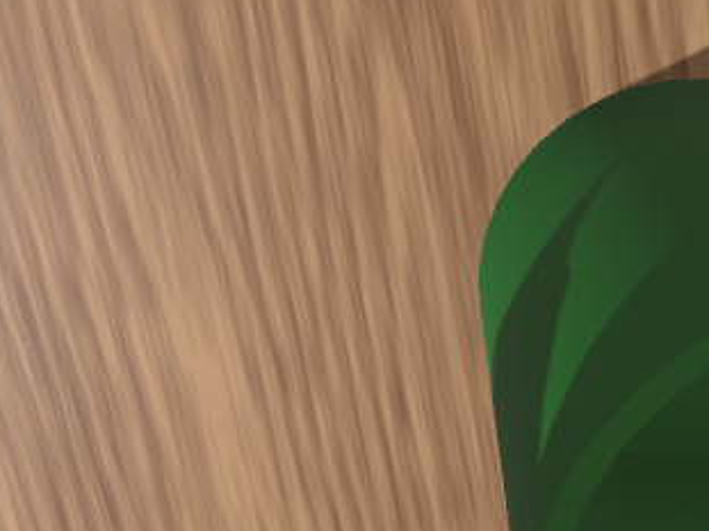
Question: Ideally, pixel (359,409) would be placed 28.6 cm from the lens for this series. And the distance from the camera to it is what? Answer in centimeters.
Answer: 23.8 cm

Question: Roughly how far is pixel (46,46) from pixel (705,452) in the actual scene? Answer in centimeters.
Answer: 14.2 cm

